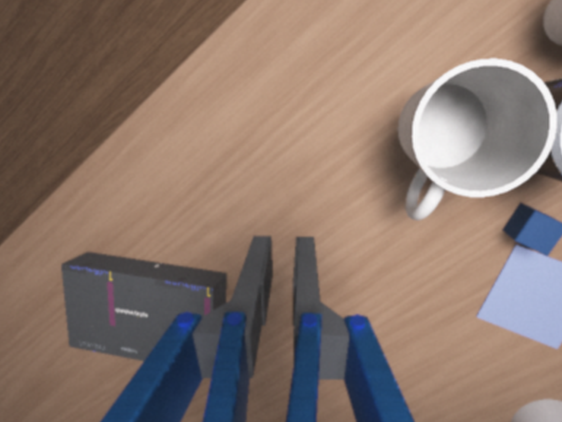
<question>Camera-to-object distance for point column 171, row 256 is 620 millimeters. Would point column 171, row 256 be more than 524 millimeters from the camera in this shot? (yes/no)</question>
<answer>Yes.</answer>
